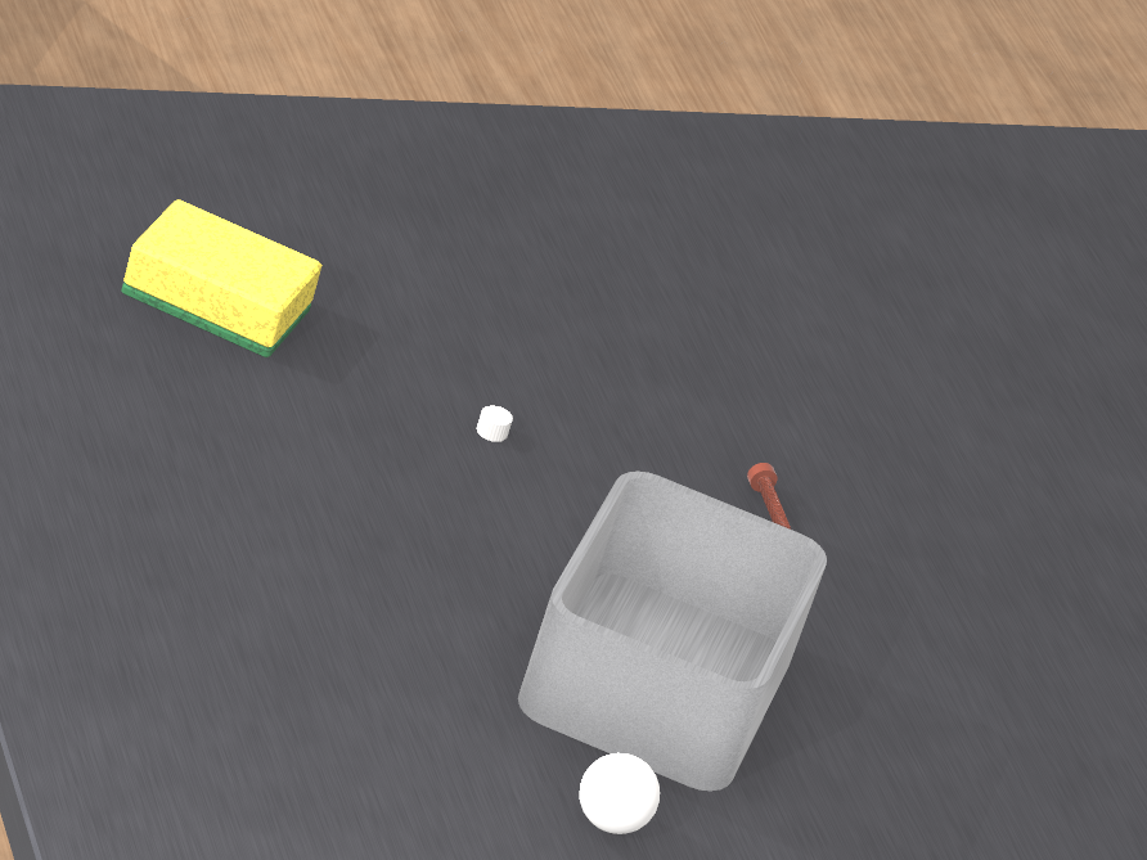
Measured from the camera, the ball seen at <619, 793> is 2.35 m away.
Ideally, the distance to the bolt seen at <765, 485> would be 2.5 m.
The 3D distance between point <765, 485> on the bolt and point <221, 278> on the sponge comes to 0.32 m.
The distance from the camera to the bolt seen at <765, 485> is 2.63 m.
